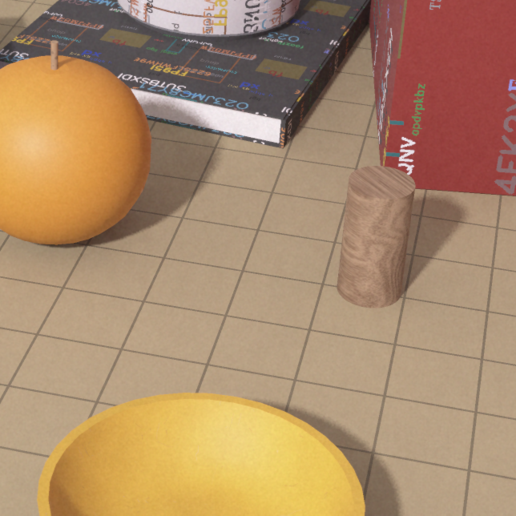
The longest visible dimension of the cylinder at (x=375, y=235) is 4.9 centimeters.
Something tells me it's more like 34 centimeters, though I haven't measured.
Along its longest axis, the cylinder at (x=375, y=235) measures 4.9 centimeters.
